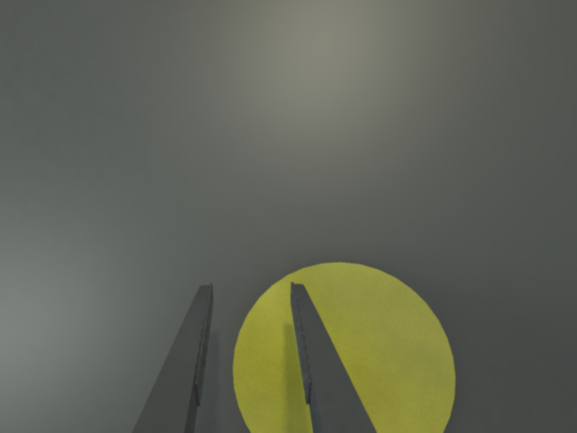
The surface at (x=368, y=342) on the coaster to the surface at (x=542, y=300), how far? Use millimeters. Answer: 74
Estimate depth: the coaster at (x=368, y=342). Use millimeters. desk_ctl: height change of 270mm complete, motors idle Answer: 167
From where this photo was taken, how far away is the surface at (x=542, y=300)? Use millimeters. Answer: 173
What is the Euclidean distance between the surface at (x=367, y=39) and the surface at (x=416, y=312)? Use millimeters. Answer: 125
